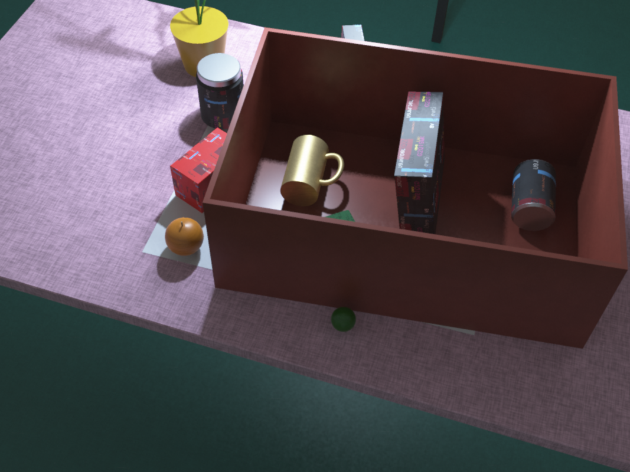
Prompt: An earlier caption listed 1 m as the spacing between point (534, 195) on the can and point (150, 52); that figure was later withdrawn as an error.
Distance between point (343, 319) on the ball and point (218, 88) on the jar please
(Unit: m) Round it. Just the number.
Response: 0.5

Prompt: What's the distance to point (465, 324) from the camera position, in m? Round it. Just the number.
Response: 1.3

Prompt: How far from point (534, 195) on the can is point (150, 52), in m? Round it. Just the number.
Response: 0.8

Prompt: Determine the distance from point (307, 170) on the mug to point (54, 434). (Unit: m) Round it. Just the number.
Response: 1.2

